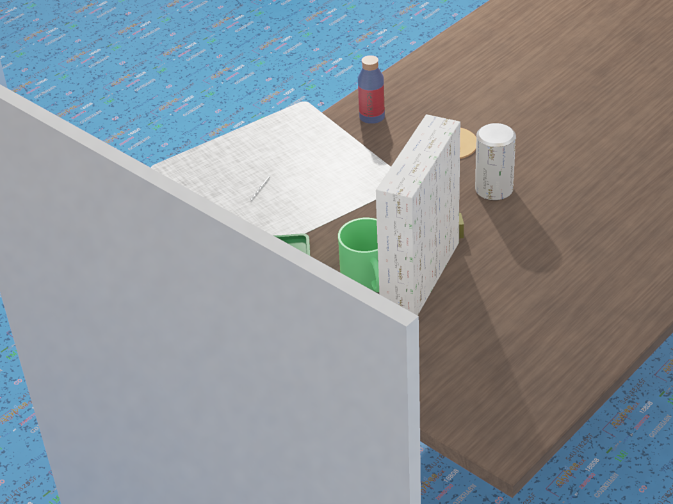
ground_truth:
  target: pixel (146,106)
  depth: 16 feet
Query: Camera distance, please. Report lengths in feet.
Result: 16
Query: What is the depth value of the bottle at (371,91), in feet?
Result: 10.6
